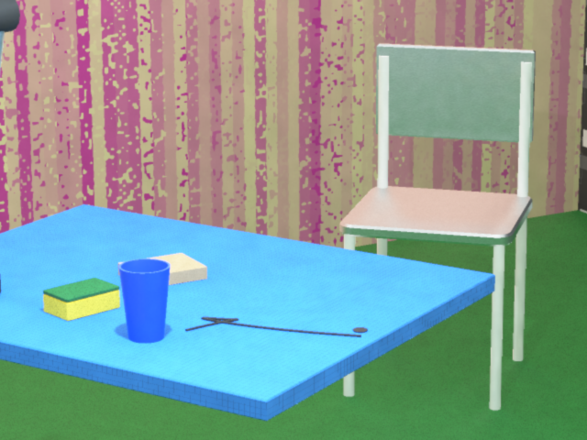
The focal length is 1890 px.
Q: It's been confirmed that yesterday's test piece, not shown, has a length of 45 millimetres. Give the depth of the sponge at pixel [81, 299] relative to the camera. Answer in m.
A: 2.82 meters
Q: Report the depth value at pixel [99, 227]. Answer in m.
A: 3.31 meters
